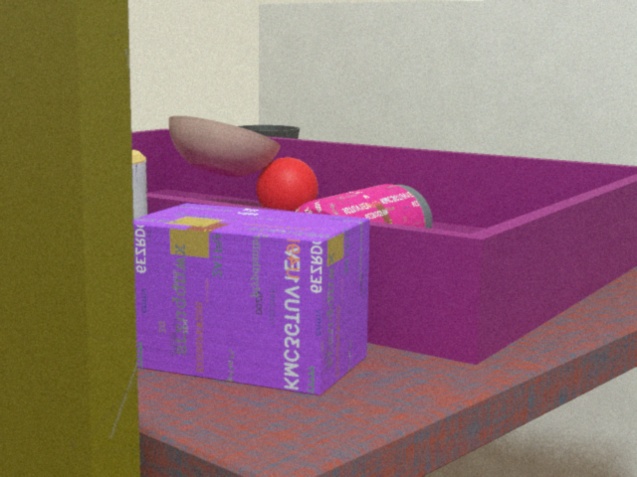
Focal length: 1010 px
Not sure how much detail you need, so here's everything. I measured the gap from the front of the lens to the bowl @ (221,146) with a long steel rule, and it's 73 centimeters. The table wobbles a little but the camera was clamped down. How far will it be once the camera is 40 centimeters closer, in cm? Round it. That would be 33 centimeters.
